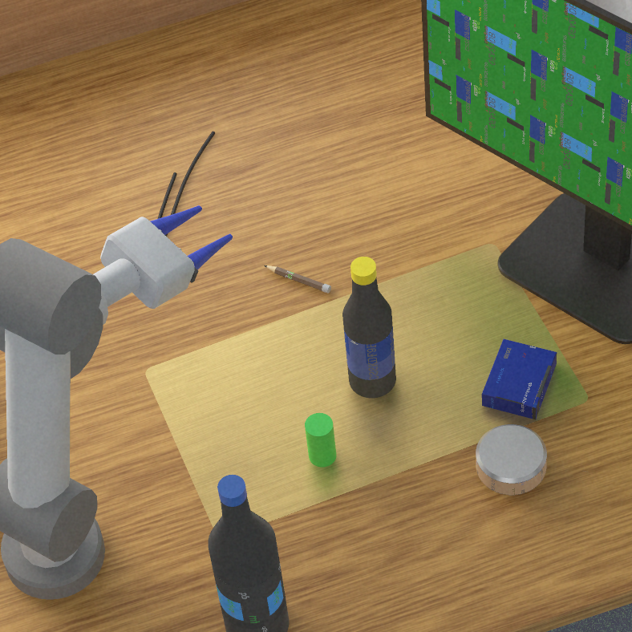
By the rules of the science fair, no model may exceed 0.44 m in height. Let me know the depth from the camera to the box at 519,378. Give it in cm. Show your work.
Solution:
Physical size ≈ 7.2 cm
Edges: (492, 368), (546, 389)
Apparent size = √((546 − 492)² + (389 − 368)²) = 58 px
Focal length ≈ 2090 px
Depth = focal length × physical size ÷ apparent size = 2090 × 7.2 ÷ 58 = 259.4 cm
